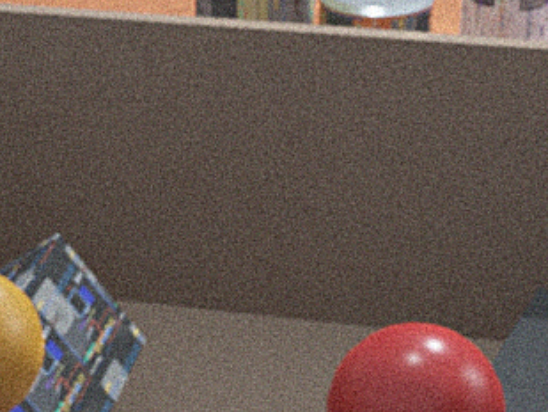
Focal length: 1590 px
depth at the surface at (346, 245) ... 849 mm
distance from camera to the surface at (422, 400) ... 589 mm
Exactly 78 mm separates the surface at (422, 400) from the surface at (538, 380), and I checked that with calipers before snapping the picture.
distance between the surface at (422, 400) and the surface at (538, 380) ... 78 mm
